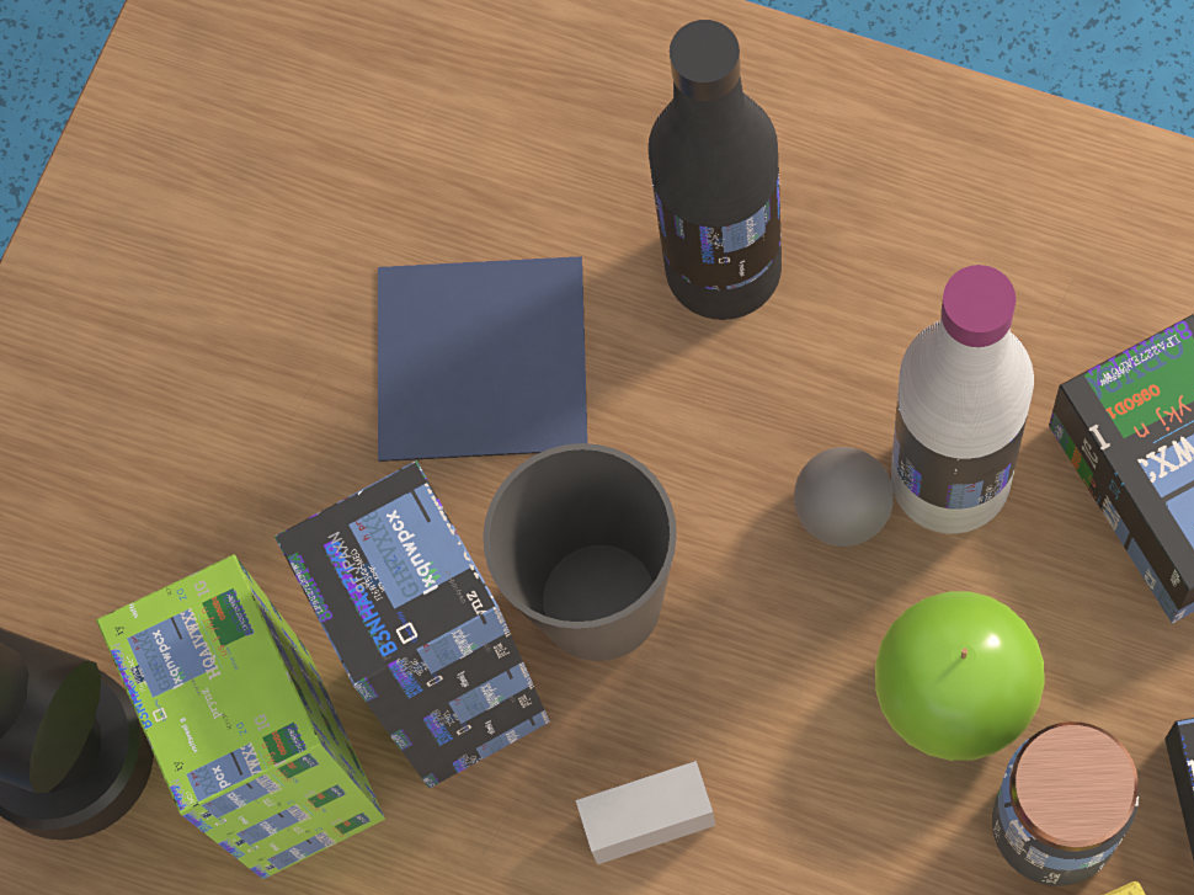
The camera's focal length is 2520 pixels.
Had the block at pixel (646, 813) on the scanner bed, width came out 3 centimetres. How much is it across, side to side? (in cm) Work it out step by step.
True span ≈ 3.0 cm (as stated)
Answer: 3.0 cm
